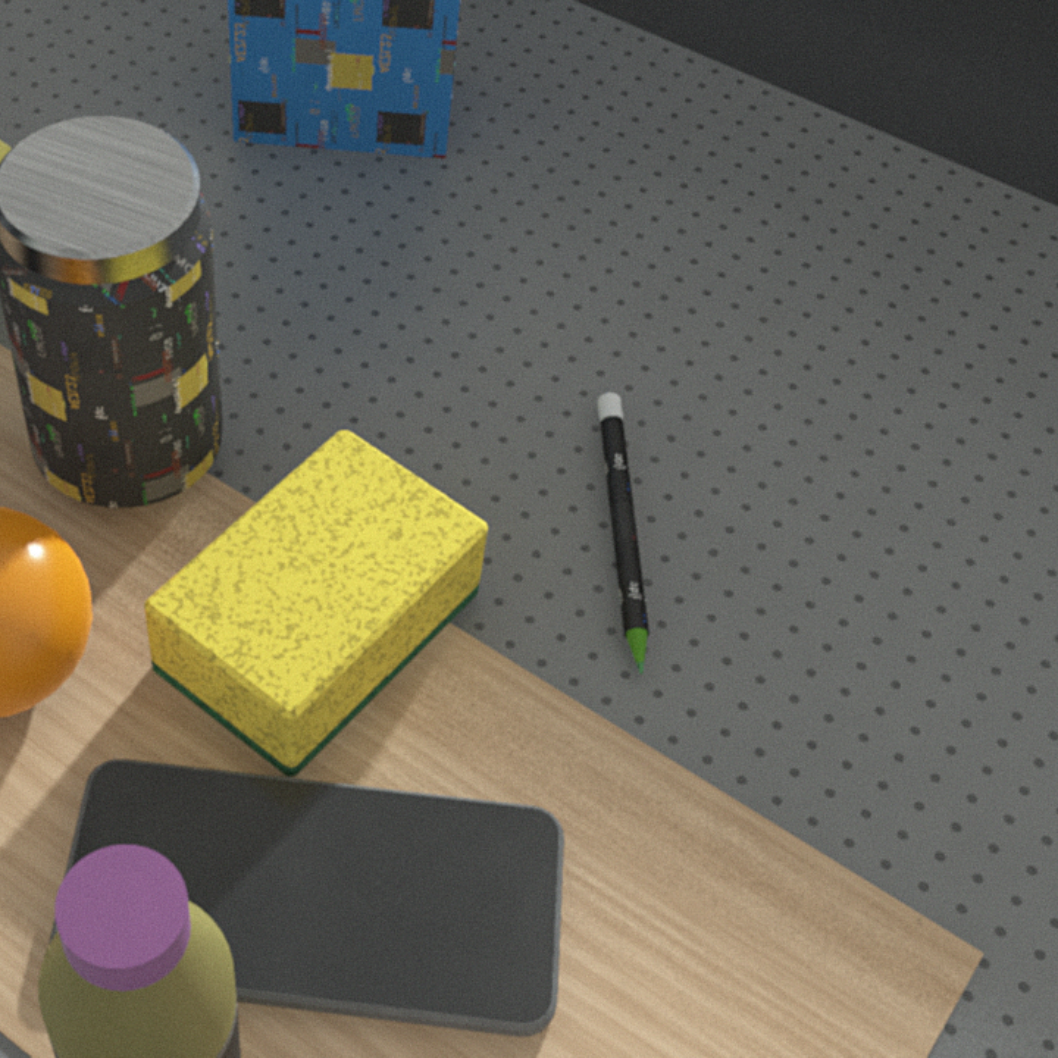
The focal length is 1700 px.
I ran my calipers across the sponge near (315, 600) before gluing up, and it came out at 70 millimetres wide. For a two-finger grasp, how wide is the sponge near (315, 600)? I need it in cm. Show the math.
Real span ≈ 7.0 cm (given)
No estimate is needed, so the answer is 7.0 cm.
